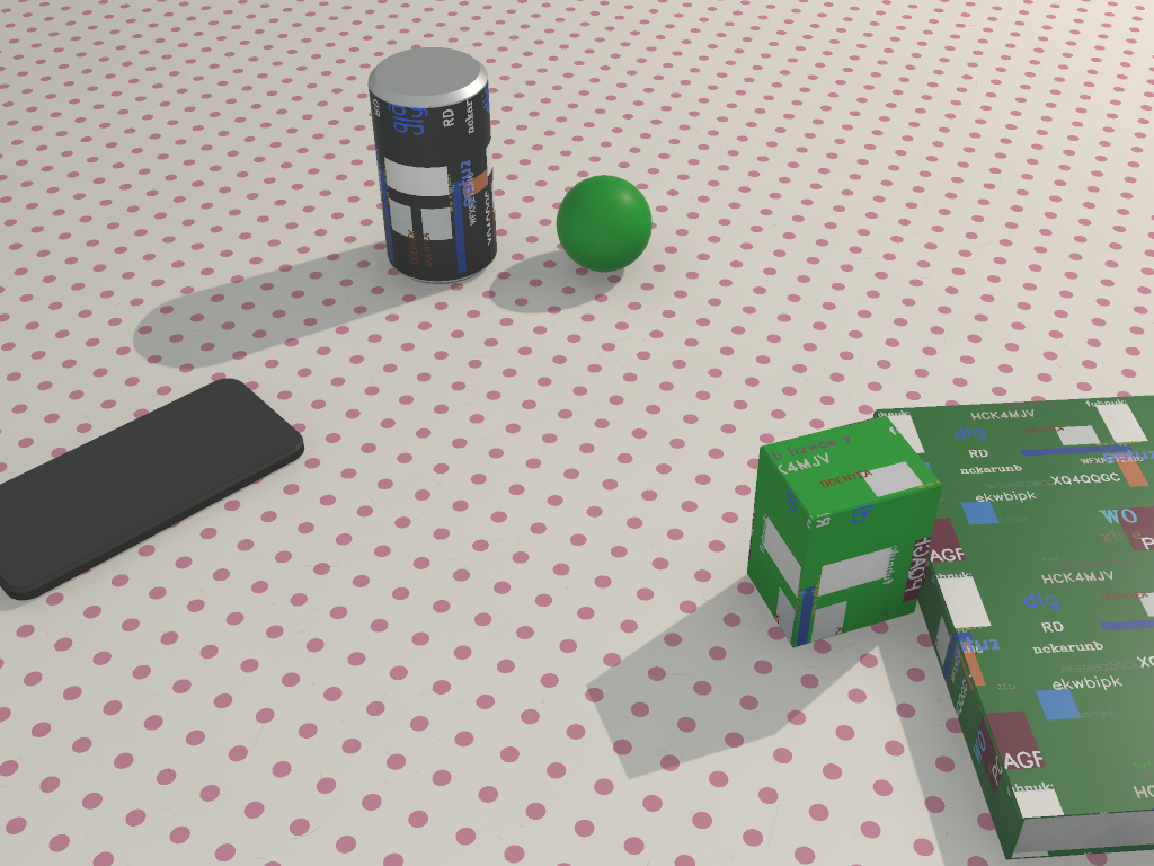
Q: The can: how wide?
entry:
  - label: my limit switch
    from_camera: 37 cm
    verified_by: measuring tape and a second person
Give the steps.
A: Distance from the camera ≈ 79.6 cm
Opposite edges: (377, 168), (492, 162)
Apparent size = √((492 − 377)² + (168 − 162)²) = 115 px
Focal length ≈ 1410 px
Actual size = distance from the camera × apparent size / focal length = 79.6 × 115 / 1410 = 6.5 cm
